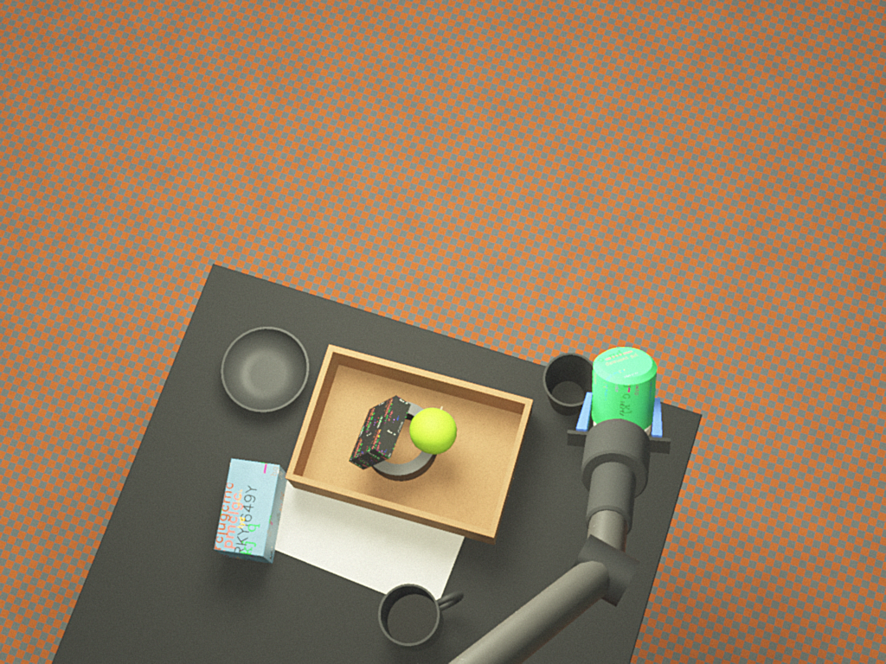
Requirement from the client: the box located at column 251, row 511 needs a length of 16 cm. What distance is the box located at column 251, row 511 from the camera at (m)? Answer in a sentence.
It's about 1.88 metres away.

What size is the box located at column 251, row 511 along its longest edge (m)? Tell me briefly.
Roughly 0.13 metres at its longest.

